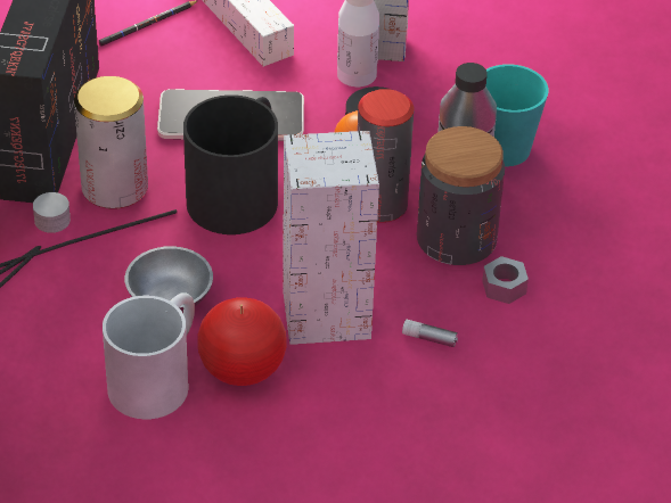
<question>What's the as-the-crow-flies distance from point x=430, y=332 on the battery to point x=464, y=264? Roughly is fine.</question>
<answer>About 0.1 meters.</answer>
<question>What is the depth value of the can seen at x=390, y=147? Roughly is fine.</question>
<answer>Roughly 1.9 meters from the viewpoint.</answer>
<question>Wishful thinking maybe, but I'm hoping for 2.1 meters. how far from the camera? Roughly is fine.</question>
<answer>Its depth is about 1.9 meters.</answer>
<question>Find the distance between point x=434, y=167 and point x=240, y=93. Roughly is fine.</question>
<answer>approx 0.3 meters</answer>
